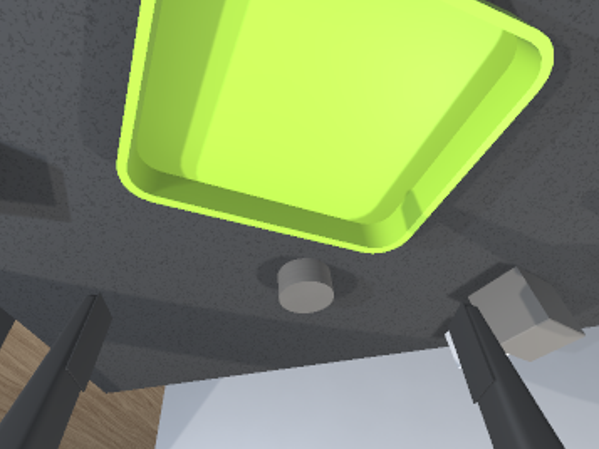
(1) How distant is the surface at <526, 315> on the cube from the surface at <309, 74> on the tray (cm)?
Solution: 26.9
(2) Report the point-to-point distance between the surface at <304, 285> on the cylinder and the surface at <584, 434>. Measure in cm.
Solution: 47.2
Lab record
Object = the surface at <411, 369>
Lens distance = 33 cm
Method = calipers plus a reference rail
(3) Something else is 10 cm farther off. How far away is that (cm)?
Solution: 43
